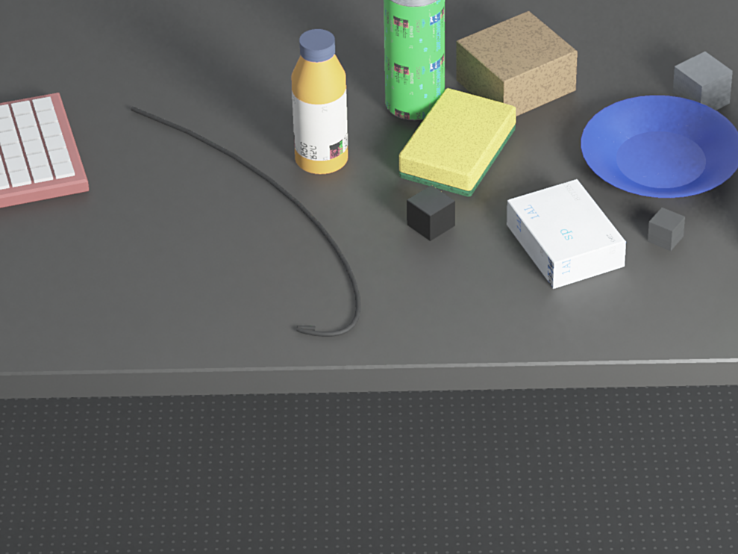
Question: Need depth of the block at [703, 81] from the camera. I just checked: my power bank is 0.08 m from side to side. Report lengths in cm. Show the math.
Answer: Real size ~ 5.3 cm
Opposite edges: (674, 69), (730, 87)
Size in the image = sqrt((730 - 674)**2 + (87 - 69)**2) = 59 px
Focal length ~ 2680 px
Distance = focal length * real size / size in the image = 2680 * 5.3 / 59 = 240.7 cm
